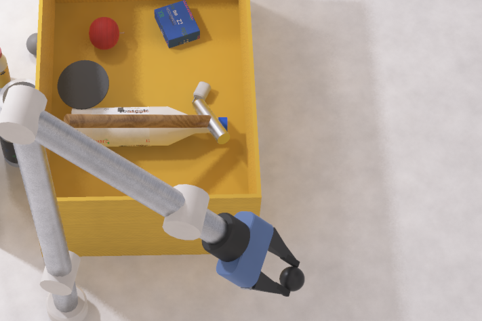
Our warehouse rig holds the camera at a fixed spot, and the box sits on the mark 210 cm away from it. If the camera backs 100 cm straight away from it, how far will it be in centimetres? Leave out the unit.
310
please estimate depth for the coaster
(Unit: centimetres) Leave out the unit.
199
